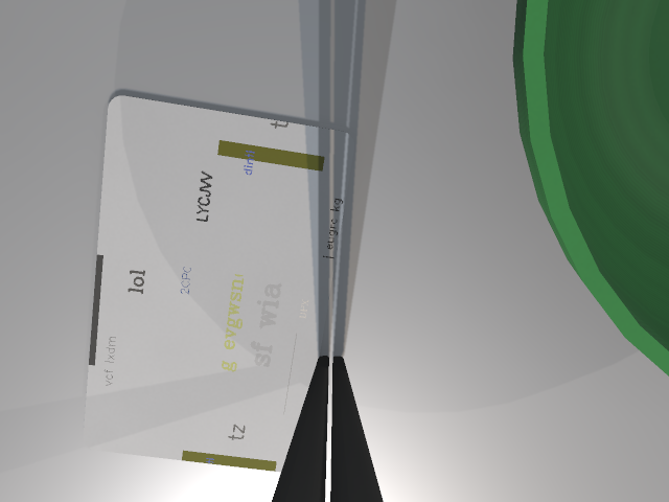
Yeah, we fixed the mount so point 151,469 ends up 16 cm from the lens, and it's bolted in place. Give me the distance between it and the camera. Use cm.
I'll go with the given 16 cm.
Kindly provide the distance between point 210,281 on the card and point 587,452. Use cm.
Straight line: 11 cm.
